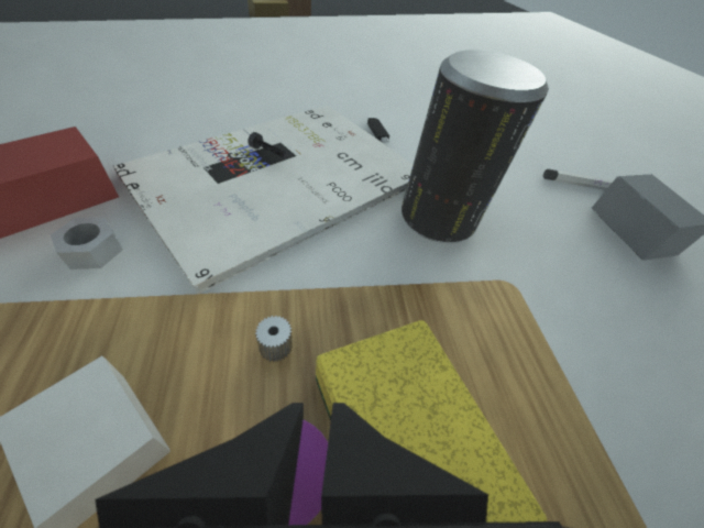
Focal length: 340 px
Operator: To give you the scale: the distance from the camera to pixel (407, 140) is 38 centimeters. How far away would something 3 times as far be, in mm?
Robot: 1140
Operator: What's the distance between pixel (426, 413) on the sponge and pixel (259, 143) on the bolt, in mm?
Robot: 264
